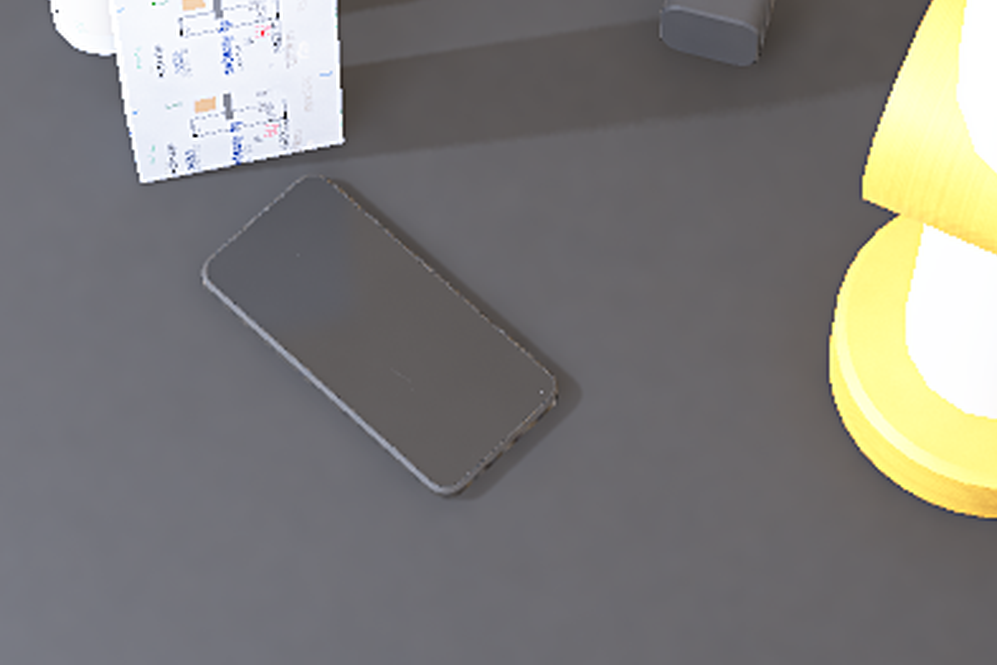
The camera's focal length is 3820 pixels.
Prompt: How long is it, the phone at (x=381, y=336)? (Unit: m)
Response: 0.14

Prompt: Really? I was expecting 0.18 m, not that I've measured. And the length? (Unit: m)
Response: 0.14

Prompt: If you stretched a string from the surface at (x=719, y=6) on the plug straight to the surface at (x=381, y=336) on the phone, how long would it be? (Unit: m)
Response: 0.19

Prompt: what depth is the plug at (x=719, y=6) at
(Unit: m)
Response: 1.55

